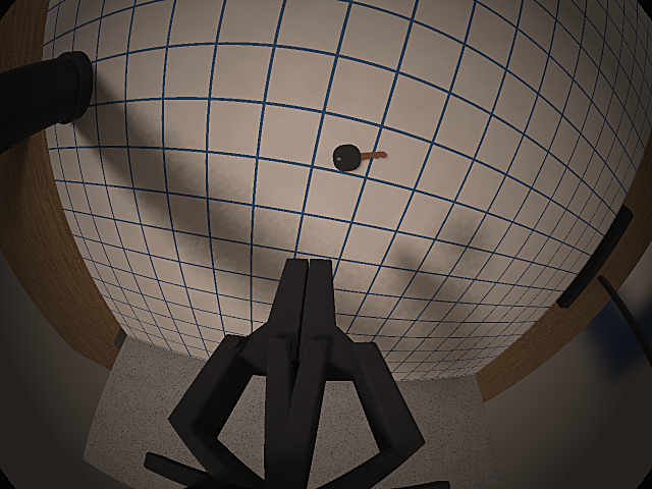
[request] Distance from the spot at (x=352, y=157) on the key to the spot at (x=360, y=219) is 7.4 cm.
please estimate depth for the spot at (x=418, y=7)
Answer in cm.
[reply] ~13.4 cm
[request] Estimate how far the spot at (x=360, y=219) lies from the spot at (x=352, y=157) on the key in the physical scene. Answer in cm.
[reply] 7.4 cm
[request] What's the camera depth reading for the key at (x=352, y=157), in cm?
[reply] ~22.6 cm
